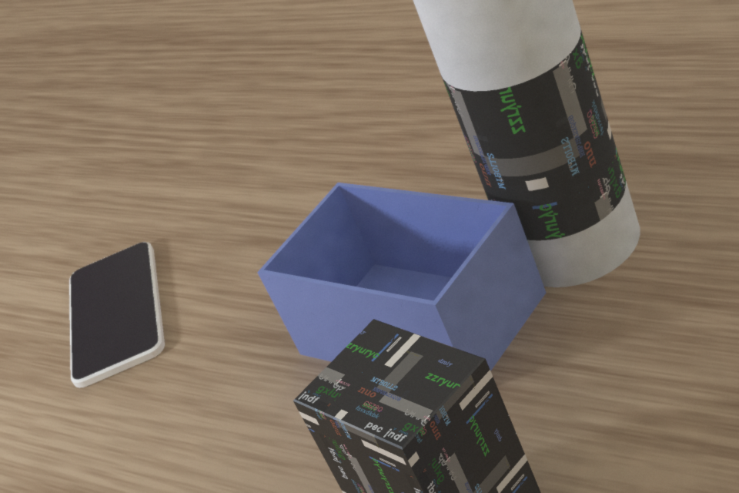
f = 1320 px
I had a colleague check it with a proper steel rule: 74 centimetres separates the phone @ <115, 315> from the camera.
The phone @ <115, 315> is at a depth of 74 centimetres.
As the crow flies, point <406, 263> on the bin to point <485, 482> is 21.2 centimetres.
